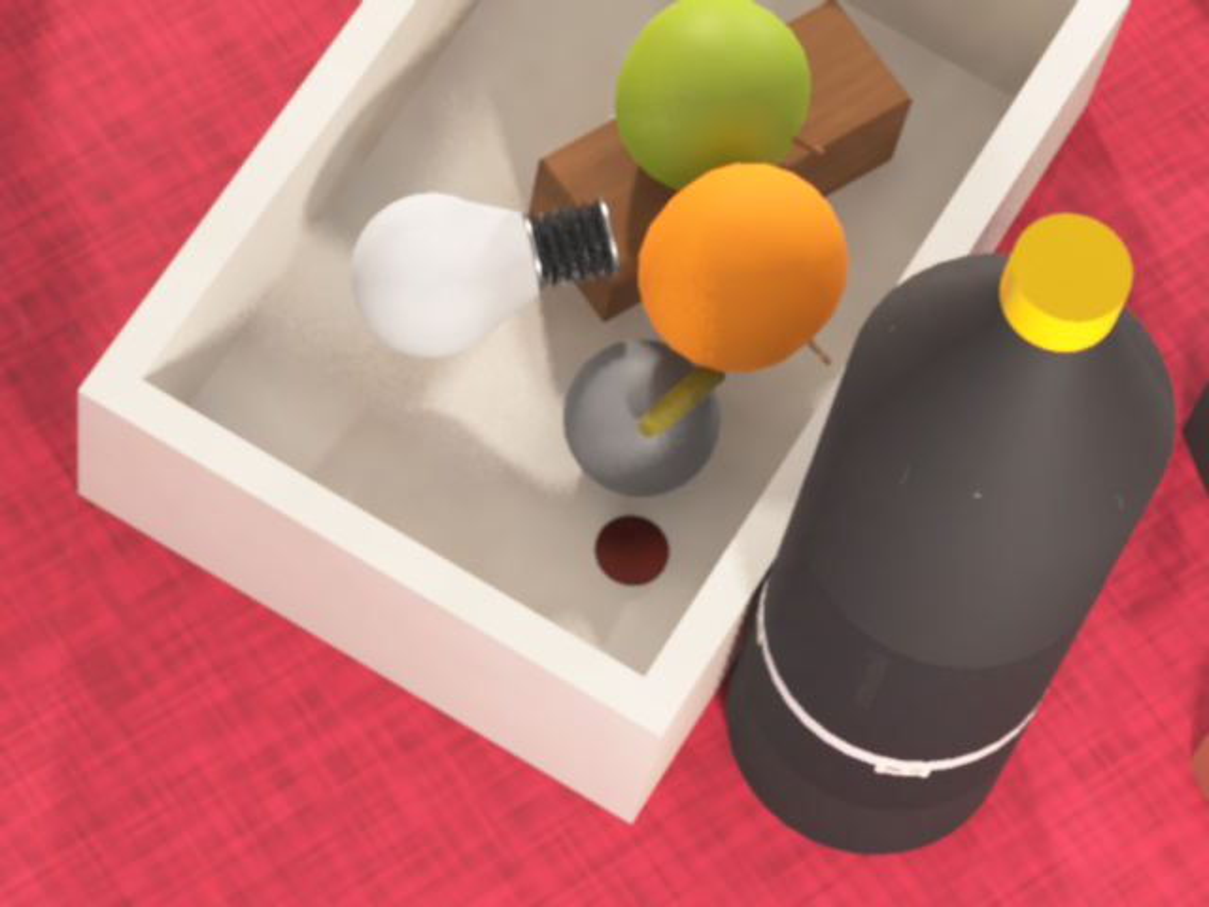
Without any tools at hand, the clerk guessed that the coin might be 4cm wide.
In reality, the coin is 2cm wide.
